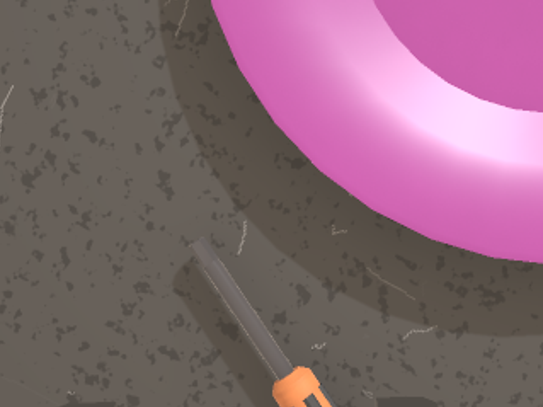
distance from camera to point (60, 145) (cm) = 31.8
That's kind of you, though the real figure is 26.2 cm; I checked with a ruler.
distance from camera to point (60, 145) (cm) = 26.2
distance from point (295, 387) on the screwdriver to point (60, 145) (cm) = 10.7
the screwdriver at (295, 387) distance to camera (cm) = 24.1
